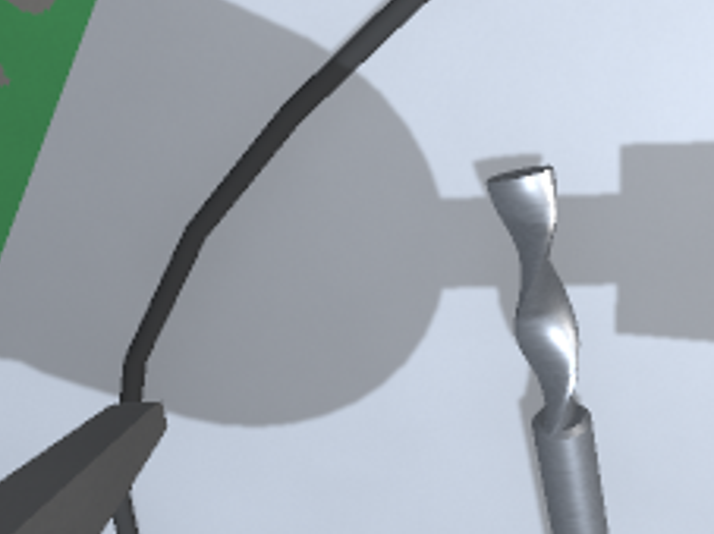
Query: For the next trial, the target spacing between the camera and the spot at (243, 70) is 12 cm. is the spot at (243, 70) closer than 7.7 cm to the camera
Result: no
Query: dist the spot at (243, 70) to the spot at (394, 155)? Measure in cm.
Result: 2.4 cm
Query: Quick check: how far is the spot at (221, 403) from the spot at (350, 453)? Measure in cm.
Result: 2.3 cm
